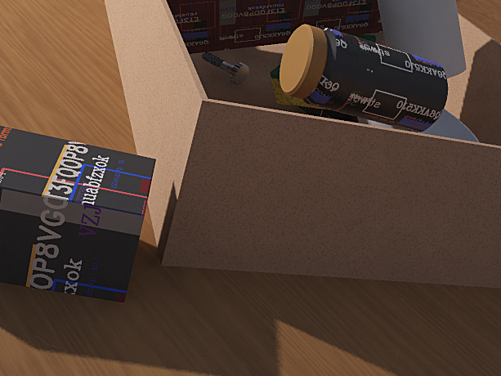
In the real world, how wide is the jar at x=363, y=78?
~2.3 inches.
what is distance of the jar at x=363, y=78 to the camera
~23.7 inches.
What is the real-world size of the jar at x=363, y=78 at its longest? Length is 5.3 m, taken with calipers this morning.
Roughly 5.3 inches. The 5.3 m figure must have the wrong number or unit.
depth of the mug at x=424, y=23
~29.1 inches.
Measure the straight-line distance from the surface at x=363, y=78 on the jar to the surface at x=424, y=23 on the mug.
~6.4 inches.
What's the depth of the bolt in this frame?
~33.5 inches.
